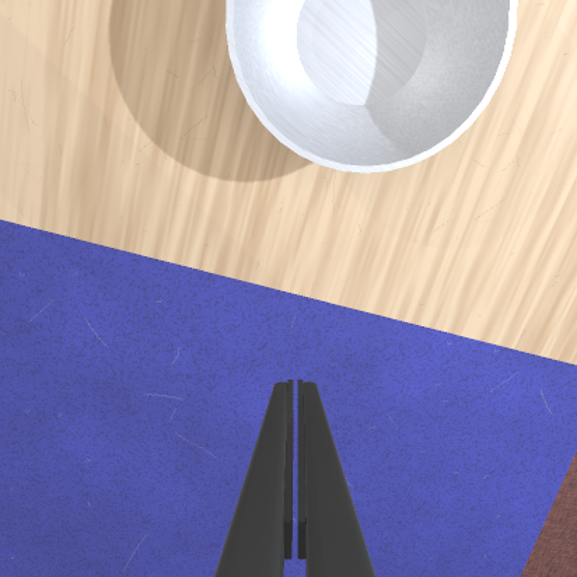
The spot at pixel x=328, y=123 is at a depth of 21.7 cm.
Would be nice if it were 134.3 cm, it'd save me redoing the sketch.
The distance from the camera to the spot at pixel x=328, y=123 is 21.7 cm.
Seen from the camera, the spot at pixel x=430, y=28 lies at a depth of 20.7 cm.
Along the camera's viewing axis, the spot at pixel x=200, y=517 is 33.7 cm out.
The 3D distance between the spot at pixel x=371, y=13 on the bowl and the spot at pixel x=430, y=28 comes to 2.8 cm.
